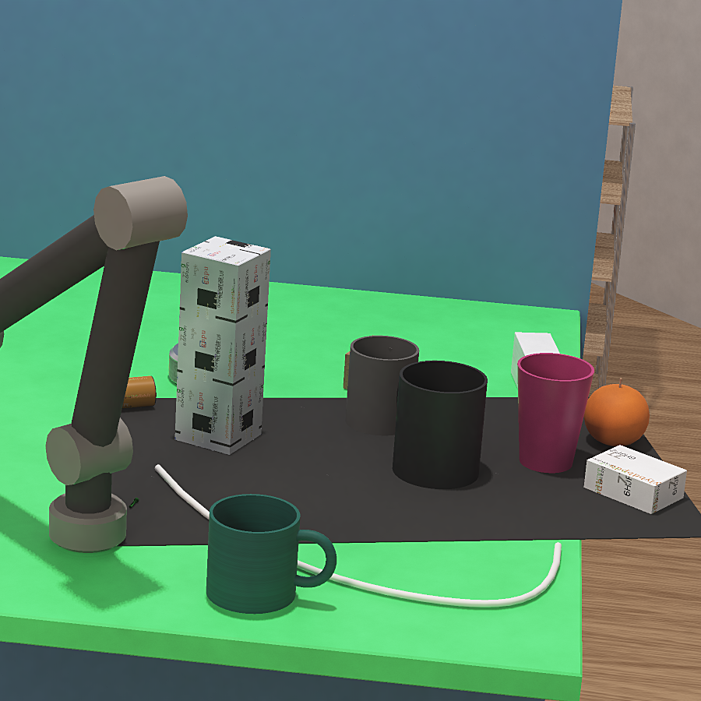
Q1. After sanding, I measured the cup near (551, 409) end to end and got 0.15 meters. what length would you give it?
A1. 0.15 meters end to end.

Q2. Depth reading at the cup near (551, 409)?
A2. 2.53 meters.

